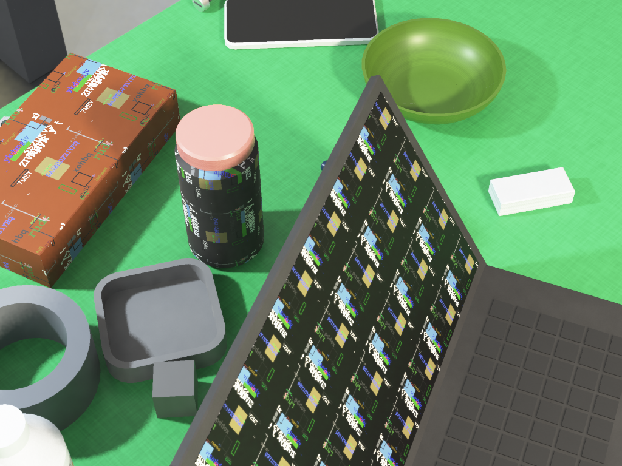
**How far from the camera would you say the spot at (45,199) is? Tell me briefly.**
It's roughly 89.6 centimeters from the lens.

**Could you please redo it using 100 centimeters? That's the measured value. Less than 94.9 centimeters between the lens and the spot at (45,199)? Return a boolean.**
false

